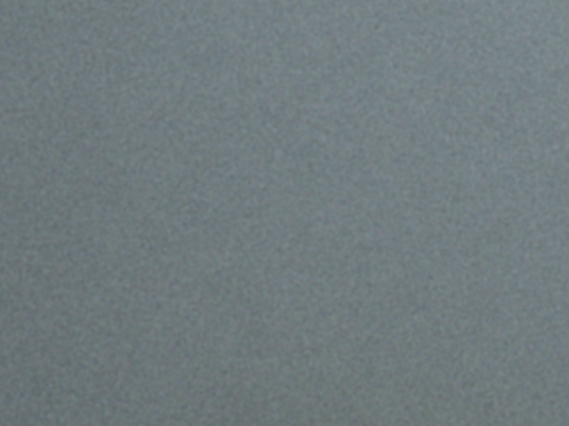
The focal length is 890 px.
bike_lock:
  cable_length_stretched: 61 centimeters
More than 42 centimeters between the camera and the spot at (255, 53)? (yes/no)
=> No
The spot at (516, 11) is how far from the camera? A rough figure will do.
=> 33 centimeters
